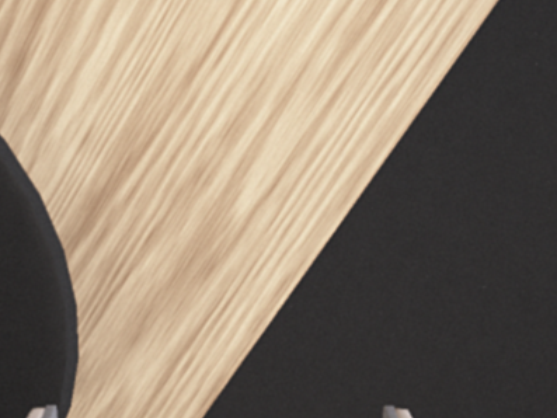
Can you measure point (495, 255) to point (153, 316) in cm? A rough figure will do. 96 centimetres
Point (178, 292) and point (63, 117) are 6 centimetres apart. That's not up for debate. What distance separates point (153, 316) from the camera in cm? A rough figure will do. 21 centimetres from the camera.
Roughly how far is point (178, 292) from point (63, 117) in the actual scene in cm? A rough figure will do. Straight line: 6 centimetres.
